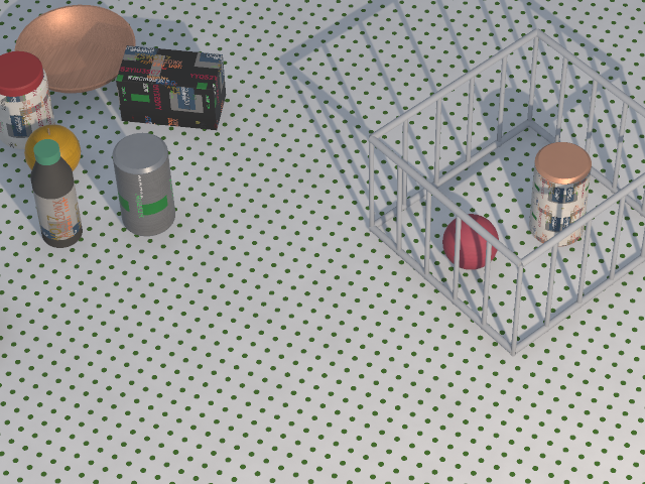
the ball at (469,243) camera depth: 2.36 m
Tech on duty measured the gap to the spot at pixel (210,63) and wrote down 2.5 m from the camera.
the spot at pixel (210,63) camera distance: 2.5 m
